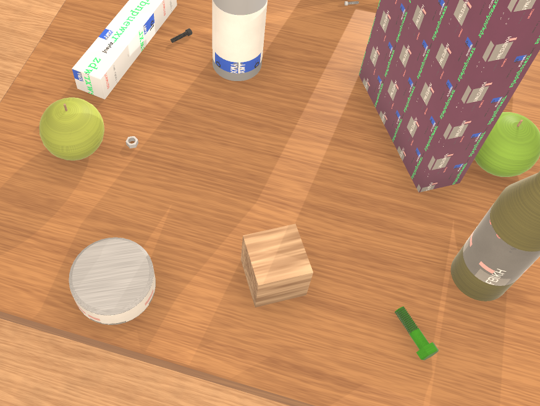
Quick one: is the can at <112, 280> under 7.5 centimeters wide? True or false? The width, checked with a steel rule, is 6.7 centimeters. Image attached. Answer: True
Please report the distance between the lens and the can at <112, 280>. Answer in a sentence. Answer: The camera depth at the can at <112, 280> is 50 centimeters.
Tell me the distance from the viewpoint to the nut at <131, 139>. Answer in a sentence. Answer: The nut at <131, 139> has a depth from the camera of 61 centimeters.
